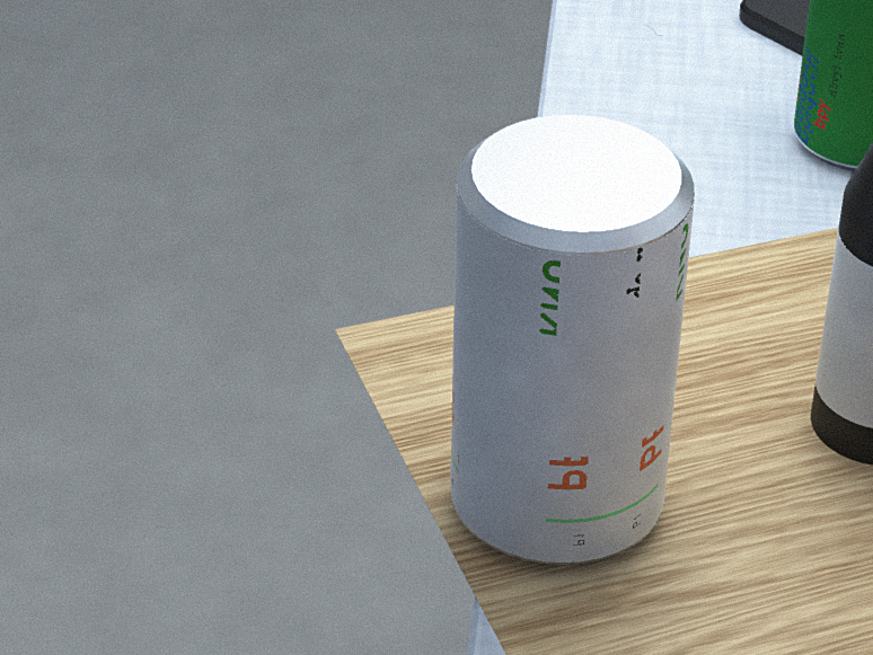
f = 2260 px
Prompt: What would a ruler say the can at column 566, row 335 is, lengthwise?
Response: Approximately 132 millimetres

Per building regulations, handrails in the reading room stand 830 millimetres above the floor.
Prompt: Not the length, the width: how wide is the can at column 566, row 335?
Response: Approximately 64 millimetres

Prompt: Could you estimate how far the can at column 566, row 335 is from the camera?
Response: Approximately 620 millimetres

